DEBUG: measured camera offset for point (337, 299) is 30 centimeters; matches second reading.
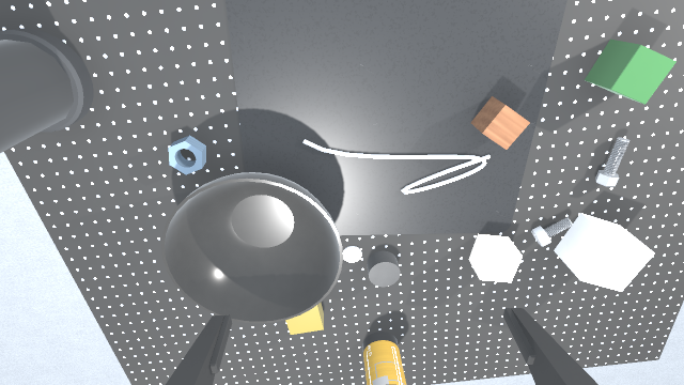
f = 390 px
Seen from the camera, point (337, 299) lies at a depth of 30 centimeters.
